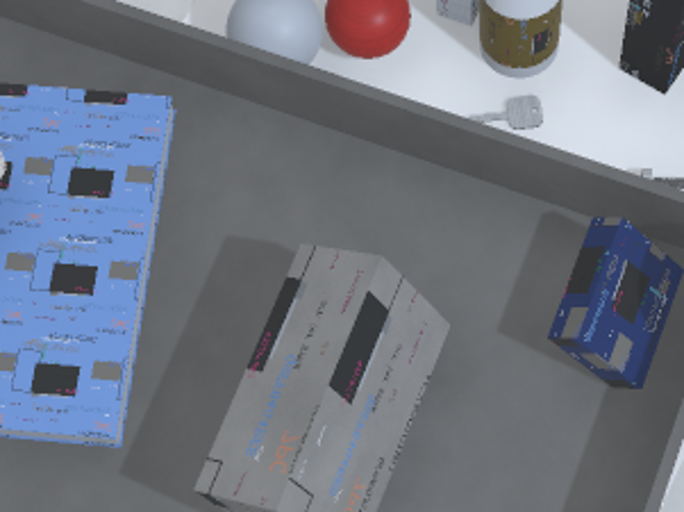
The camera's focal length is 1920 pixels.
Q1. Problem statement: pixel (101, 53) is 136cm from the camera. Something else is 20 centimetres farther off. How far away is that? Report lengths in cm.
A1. 156 centimetres

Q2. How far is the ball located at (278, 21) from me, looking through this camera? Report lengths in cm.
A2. About 129.1 centimetres

